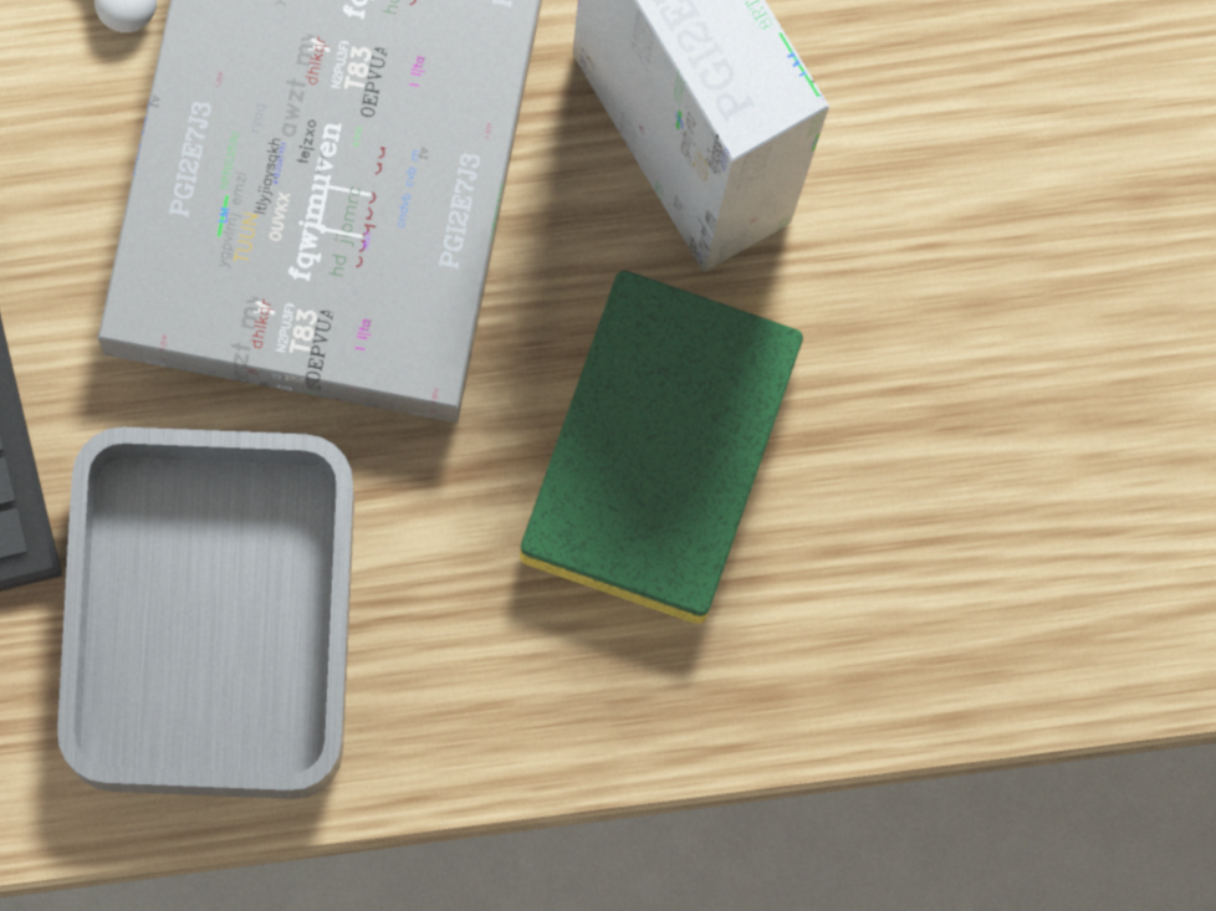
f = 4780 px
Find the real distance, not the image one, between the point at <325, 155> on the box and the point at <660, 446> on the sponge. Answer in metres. 0.16
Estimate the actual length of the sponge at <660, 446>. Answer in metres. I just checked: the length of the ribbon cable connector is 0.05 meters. 0.11
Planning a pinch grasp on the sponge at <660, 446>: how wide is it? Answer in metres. 0.07
